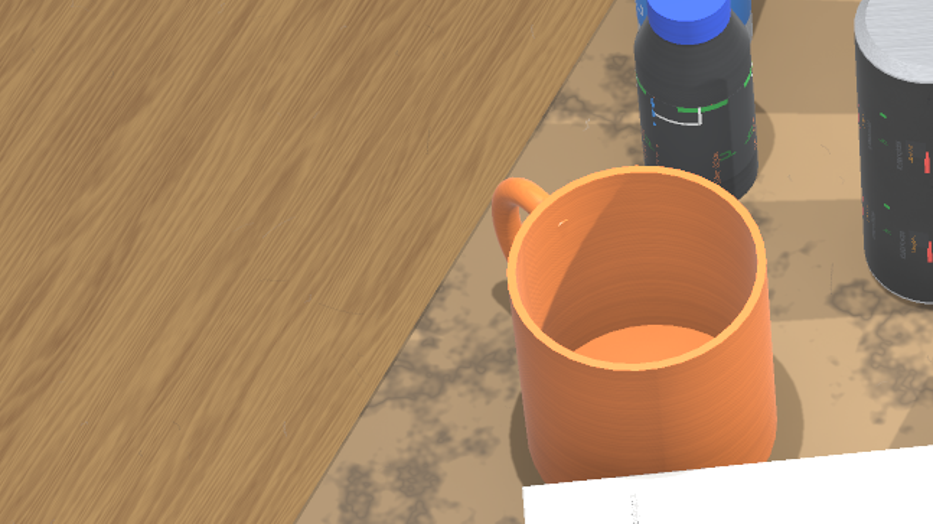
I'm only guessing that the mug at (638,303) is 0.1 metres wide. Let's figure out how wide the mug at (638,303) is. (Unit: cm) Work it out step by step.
Distance from the camera ≈ 185.7 cm
Endpoints: (514, 332), (769, 306)
Size in pixels = √((769 − 514)² + (332 − 306)²) = 256 px
Focal length ≈ 5400 px
True size = distance from the camera × size in pixels ÷ focal length = 185.7 × 256 ÷ 5400 = 8.8 cm
